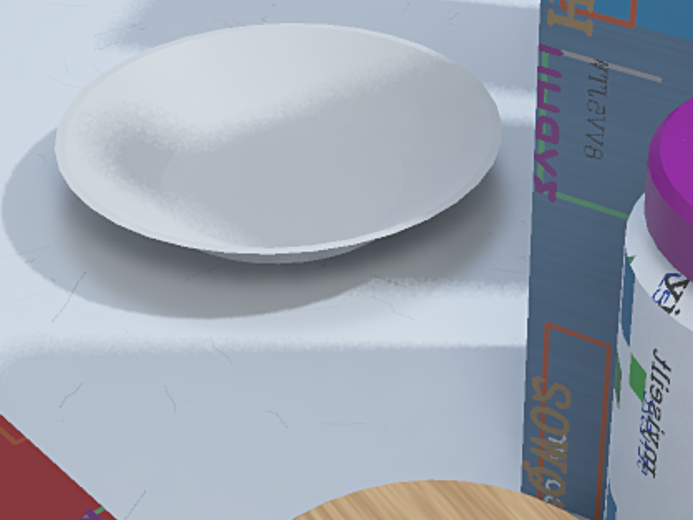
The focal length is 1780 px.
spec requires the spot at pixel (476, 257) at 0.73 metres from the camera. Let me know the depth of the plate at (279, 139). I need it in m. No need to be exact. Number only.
0.61
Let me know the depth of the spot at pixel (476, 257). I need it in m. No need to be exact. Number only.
0.56
